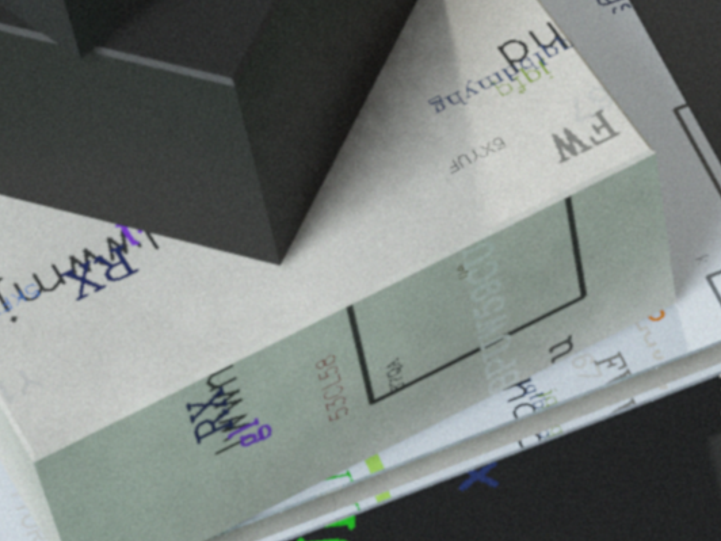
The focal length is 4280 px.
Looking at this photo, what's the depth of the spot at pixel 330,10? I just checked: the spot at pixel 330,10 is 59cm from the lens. You said it's 59cm.
